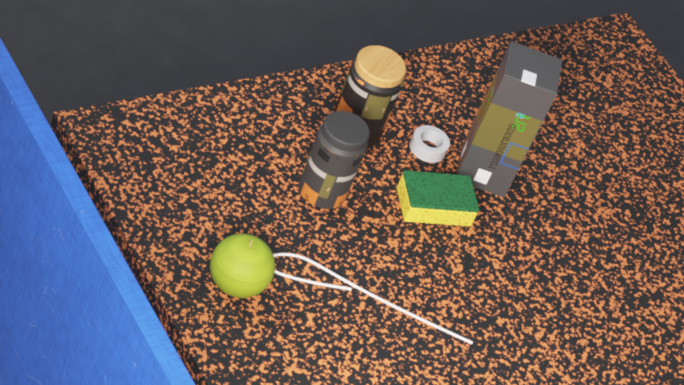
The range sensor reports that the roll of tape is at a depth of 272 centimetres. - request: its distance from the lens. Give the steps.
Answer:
Distance from the camera: about 272.0 cm (as stated)
There's nothing to calculate: the depth is 272.0 cm.
